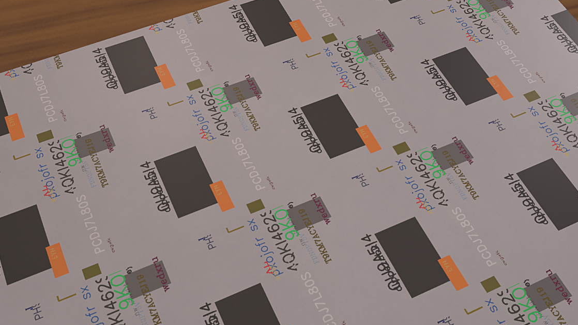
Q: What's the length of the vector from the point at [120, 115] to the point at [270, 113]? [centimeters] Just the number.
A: 5
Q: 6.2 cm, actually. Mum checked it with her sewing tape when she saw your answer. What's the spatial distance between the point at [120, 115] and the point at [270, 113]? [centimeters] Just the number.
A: 6.2
